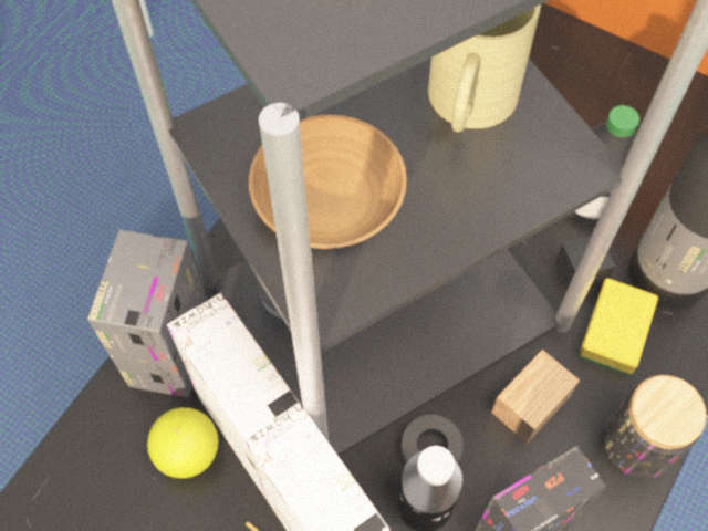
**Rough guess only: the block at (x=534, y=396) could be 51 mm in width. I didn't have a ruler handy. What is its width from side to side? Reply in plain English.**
Probably around 49 mm.

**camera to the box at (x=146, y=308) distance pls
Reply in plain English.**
The box at (x=146, y=308) sits about 848 mm away.

